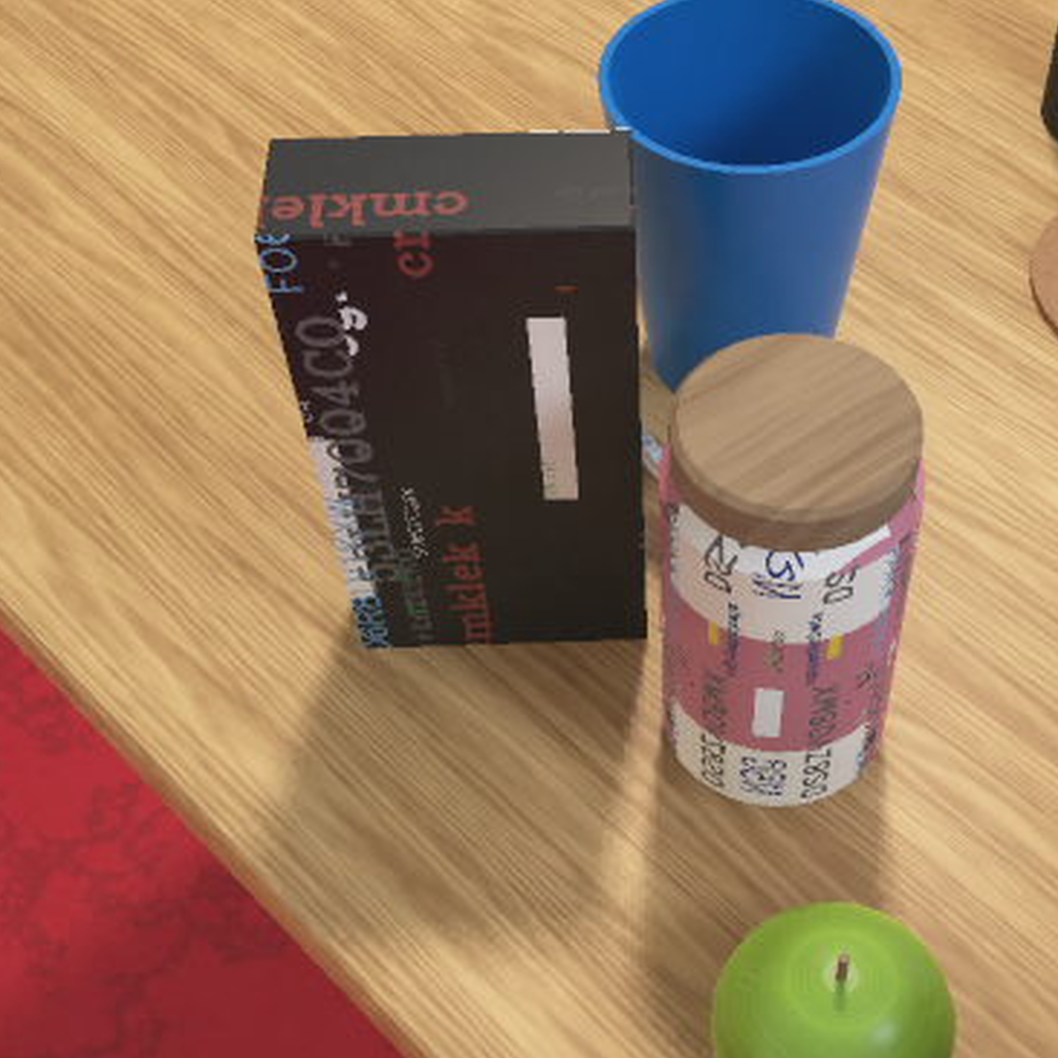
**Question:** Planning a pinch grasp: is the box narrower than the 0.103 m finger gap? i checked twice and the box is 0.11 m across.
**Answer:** nope

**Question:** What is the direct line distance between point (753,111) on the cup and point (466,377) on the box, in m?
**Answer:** 0.237 m

